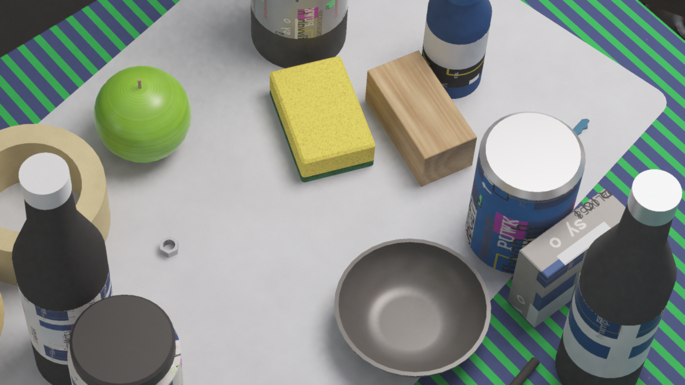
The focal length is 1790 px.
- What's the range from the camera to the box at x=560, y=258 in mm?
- 1234 mm
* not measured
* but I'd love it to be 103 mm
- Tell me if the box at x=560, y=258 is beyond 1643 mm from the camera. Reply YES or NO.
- NO
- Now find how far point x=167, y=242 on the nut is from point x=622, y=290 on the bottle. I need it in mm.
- 355 mm
